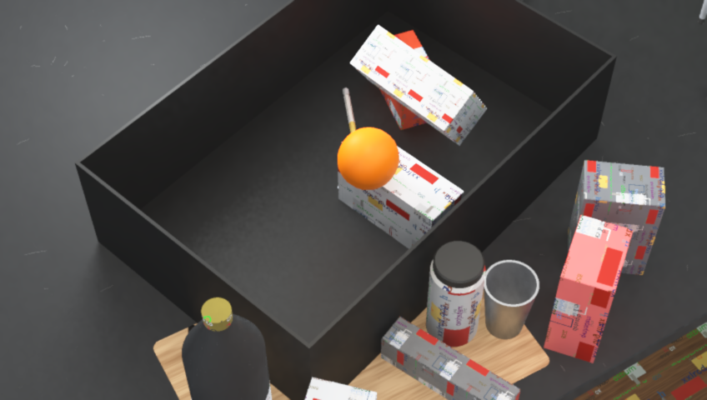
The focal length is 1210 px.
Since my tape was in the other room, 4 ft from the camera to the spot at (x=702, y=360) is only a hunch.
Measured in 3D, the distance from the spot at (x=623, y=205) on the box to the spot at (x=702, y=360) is 3.7 ft.
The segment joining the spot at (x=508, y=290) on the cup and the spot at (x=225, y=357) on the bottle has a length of 1.5 ft.
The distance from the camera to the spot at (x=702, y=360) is 8.2 ft.
